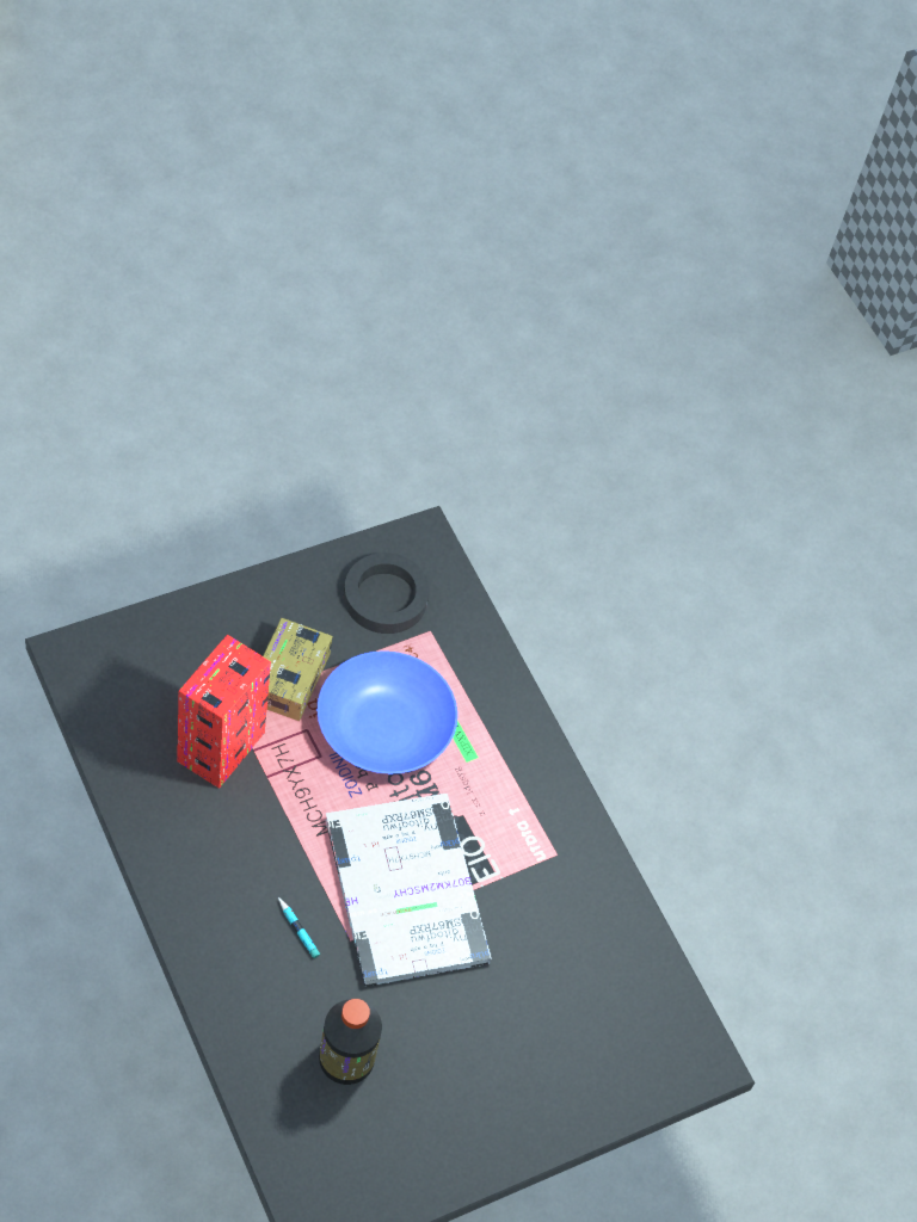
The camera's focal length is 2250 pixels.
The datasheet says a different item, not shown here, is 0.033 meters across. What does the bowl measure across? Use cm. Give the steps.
Distance ≈ 280.8 cm
Endpoints: (318, 712), (456, 712)
Apparent span = 456 - 318 = 138 px
True span = distance × apparent span / focal length = 280.8 × 138 / 2250 = 17.2 cm
